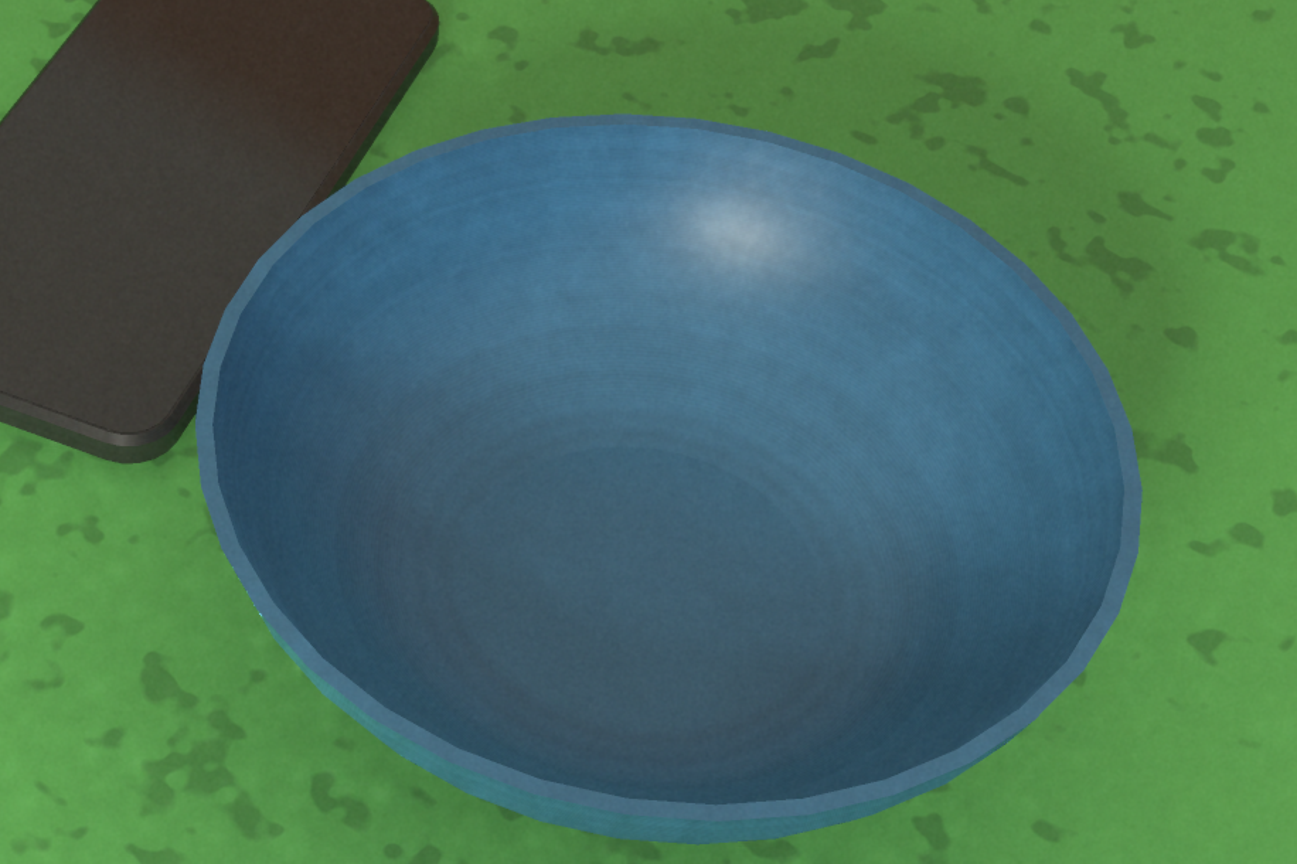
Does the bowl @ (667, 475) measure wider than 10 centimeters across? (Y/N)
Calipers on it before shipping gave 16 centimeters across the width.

Y

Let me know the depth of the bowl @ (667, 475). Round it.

Approximately 54 centimeters

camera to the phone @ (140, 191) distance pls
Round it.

Approximately 58 centimeters

